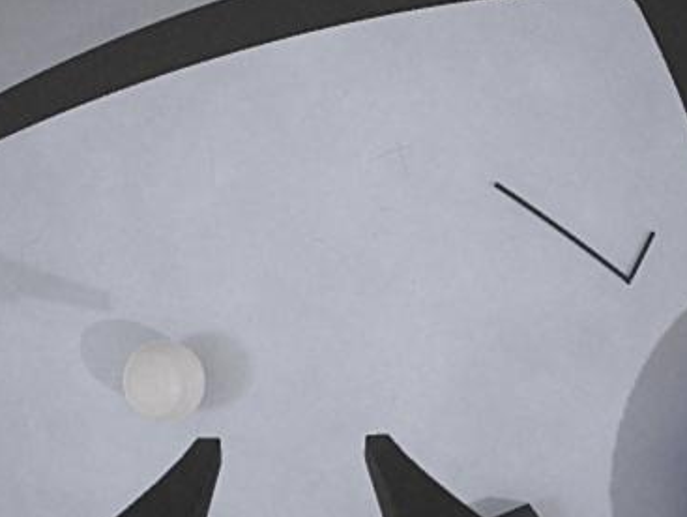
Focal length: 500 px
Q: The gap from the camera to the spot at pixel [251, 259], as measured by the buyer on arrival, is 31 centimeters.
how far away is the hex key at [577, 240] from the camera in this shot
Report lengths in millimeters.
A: The camera is 285 mm from the hex key at [577, 240].
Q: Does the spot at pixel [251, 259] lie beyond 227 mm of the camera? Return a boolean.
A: true
